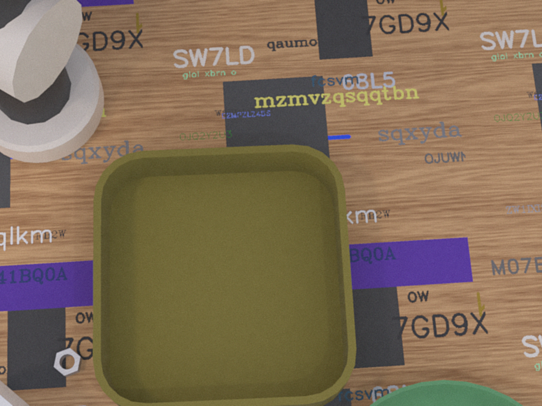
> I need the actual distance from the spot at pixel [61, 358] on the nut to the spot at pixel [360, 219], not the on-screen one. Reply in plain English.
0.271 m
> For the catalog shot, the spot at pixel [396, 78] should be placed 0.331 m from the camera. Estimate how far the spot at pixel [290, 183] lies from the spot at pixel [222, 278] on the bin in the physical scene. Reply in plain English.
Looks like 0.1 m.
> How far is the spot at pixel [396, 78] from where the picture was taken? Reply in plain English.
I'd estimate 0.909 m.
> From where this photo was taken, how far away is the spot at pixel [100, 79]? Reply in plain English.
That's 0.906 m.
